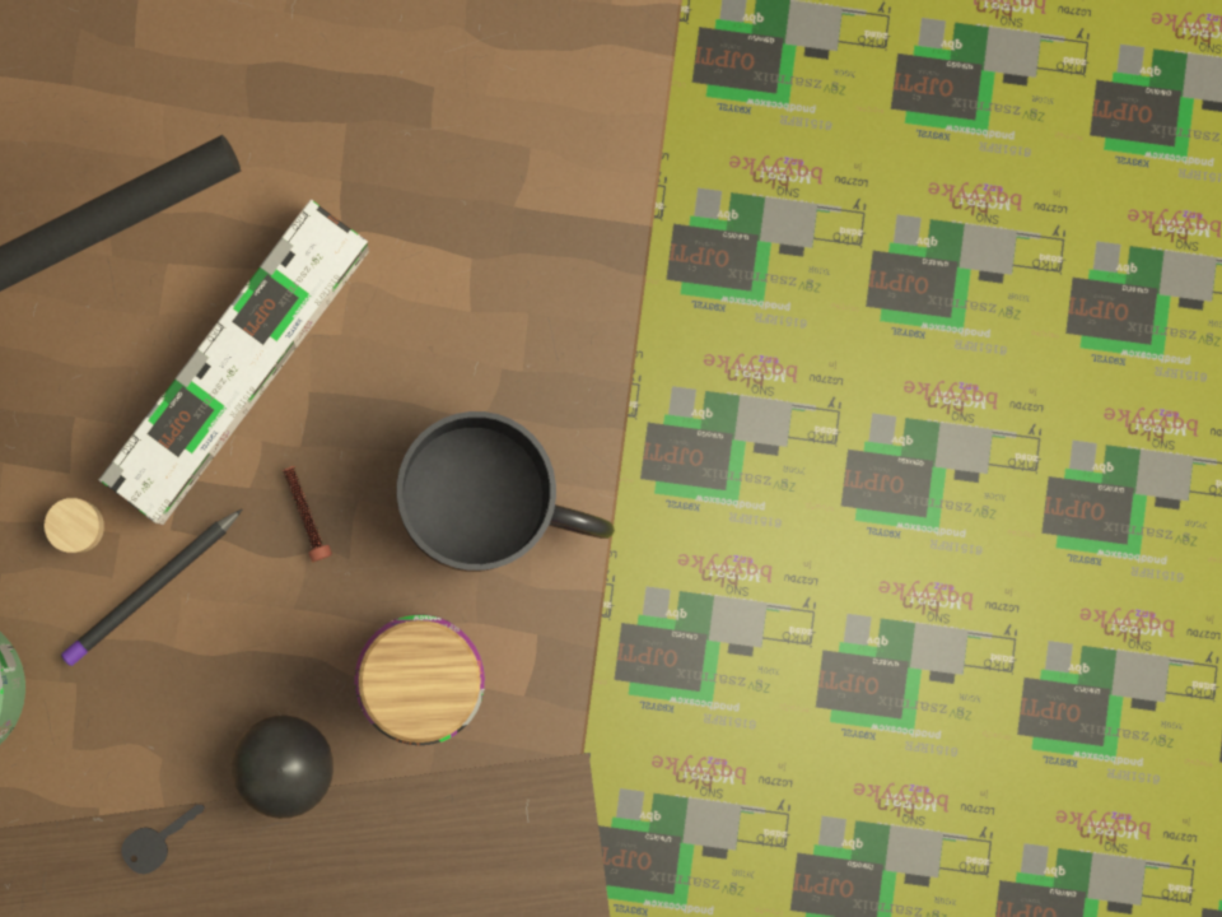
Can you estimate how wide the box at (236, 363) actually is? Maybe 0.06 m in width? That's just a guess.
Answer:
0.04 m
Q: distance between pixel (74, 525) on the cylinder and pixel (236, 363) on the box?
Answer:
0.13 m
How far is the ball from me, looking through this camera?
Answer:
1.33 m
